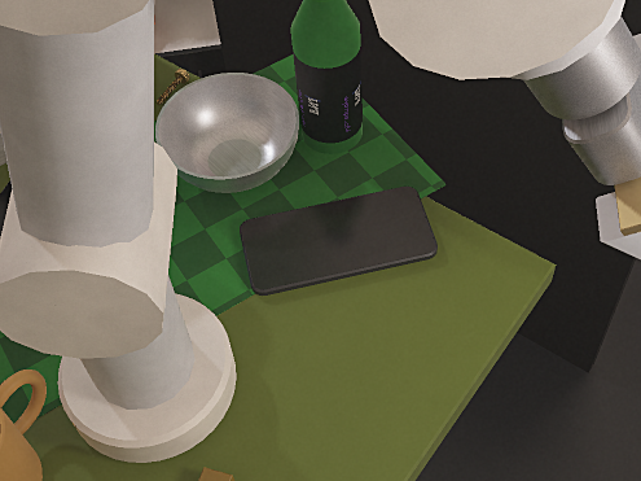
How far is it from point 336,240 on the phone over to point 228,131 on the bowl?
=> 16.3cm
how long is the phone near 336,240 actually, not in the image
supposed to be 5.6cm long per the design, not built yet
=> 15.7cm
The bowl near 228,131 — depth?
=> 84cm
